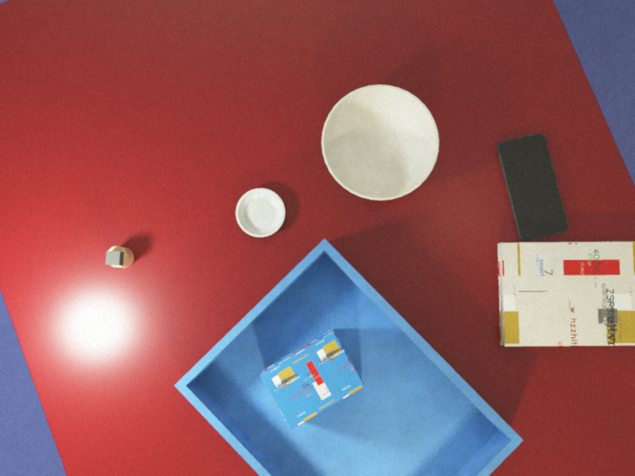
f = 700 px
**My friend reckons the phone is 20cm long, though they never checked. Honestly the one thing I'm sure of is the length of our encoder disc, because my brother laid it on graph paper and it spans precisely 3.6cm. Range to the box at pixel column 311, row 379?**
Somewhere near 98.2cm.

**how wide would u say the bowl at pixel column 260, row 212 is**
I'd put it at 7.5cm.

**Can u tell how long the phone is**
Estimated 15.9cm.

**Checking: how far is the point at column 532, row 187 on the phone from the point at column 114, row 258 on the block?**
They're about 64.2cm apart.

